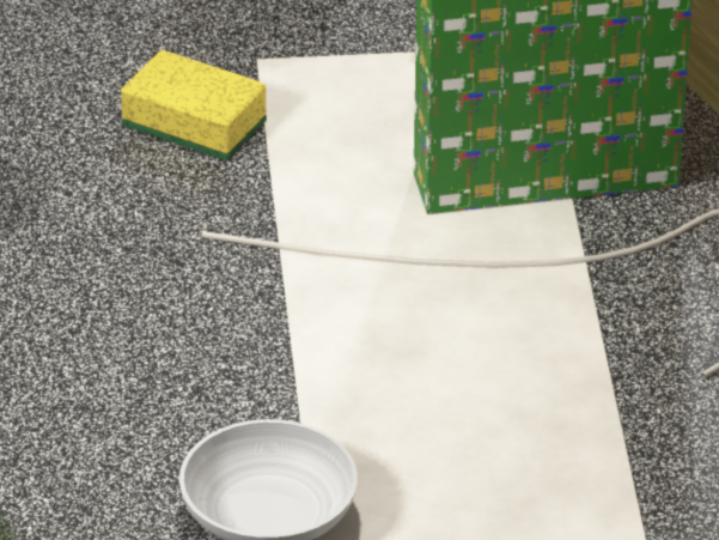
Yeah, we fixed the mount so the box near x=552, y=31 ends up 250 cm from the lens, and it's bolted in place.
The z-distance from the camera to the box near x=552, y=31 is 250 cm.
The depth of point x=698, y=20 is 297 cm.
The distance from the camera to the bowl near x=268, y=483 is 236 cm.
